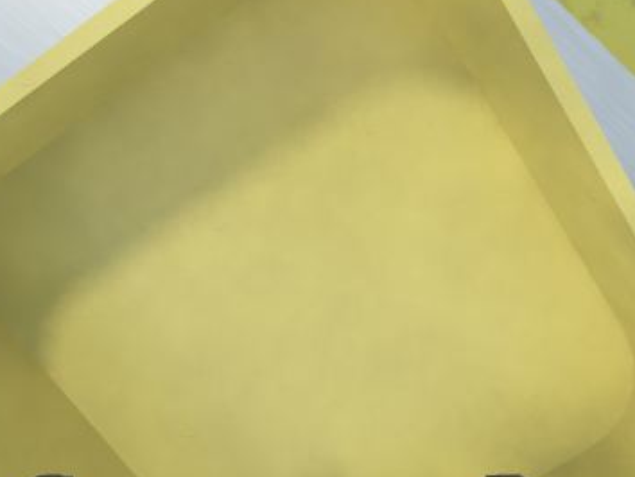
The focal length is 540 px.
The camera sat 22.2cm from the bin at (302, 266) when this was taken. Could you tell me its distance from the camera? 22.2cm.
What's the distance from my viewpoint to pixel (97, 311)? 22.8cm.
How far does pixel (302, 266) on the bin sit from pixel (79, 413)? 11.6cm.
